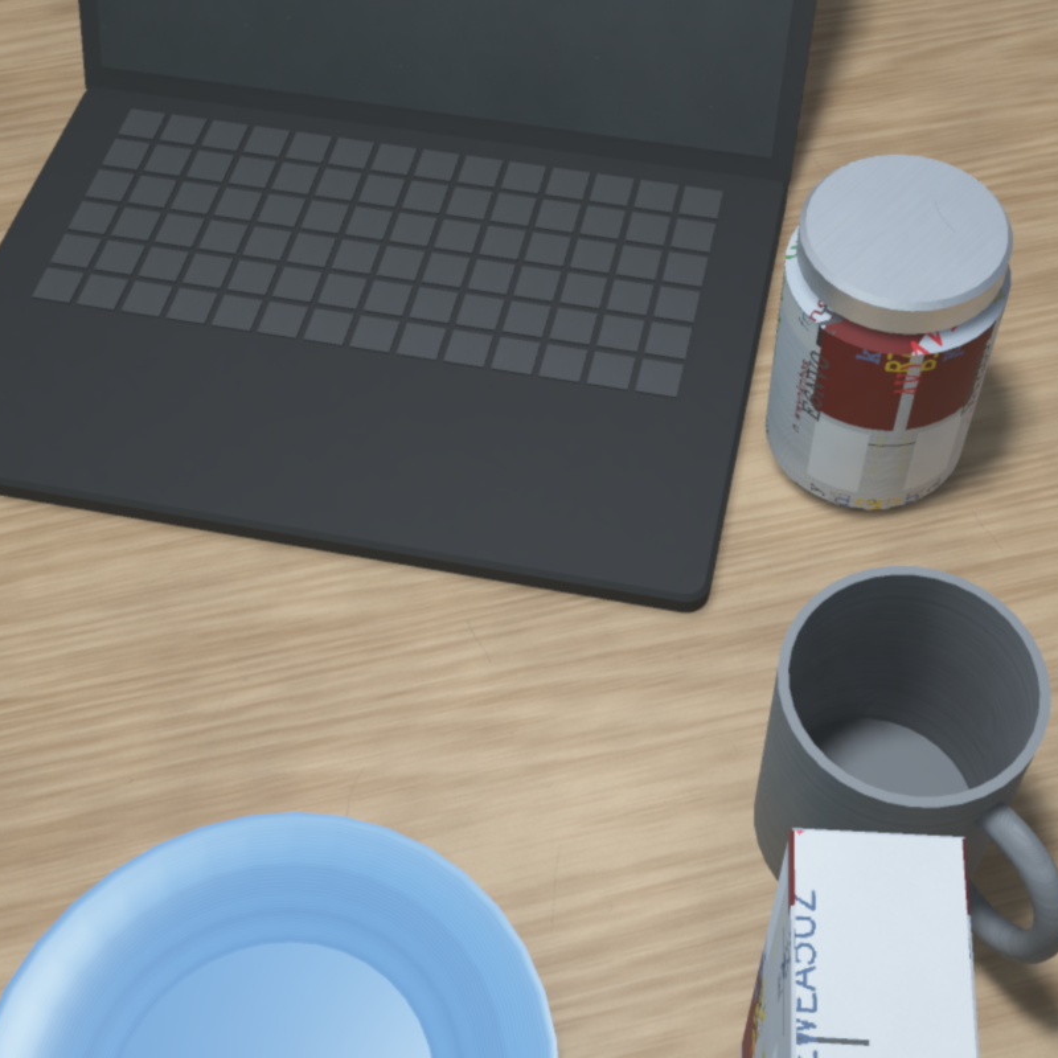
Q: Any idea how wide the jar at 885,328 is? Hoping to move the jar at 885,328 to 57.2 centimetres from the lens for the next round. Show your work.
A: Distance ≈ 52.7 cm
Edges: (778, 318), (991, 345)
Size in pixels = sqrt((991 - 778)^2 + (345 - 318)^2) = 215 px
Focal length ≈ 1580 px
Actual size = distance * size in pixels / focal length = 52.7 * 215 / 1580 = 7.2 cm
